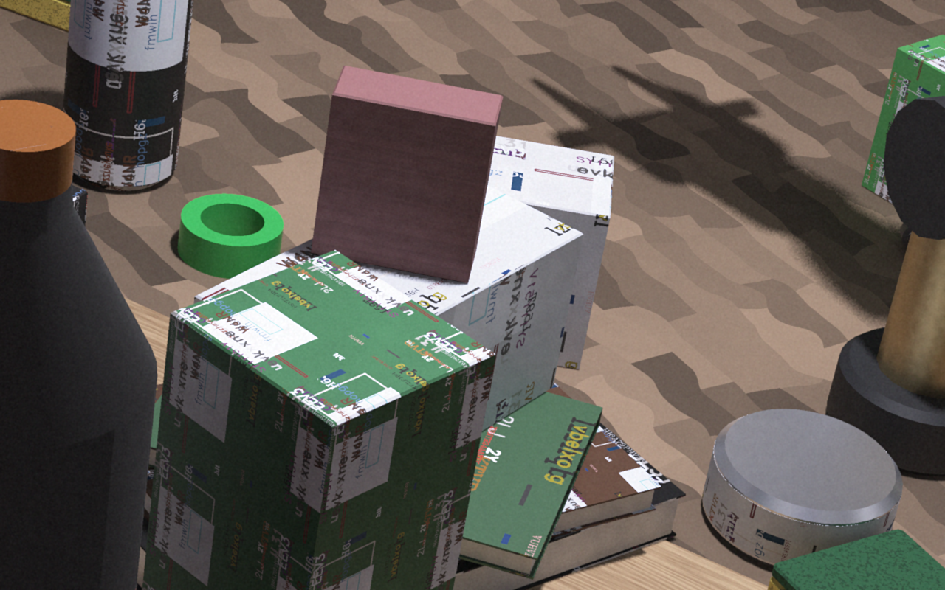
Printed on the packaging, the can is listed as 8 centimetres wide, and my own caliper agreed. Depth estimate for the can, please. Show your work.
Real span ≈ 8.0 cm (from the question)
Edge pixels: (703, 508), (886, 452)
Span in pixels = sqrt((886 - 703)^2 + (508 - 452)^2) = 191 px
Focal length ≈ 2510 px
Depth = focal length * real span / span in pixels = 2510 * 8.0 / 191 = 105.1 cm
